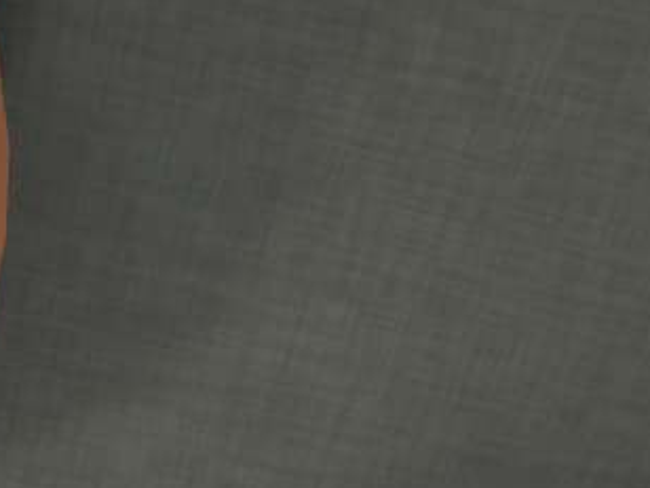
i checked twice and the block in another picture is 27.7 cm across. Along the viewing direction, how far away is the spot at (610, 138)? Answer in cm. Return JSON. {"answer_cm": 18.3}
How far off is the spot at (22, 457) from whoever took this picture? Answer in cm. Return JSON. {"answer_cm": 18.9}
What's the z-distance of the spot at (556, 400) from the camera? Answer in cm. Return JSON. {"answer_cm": 19.8}
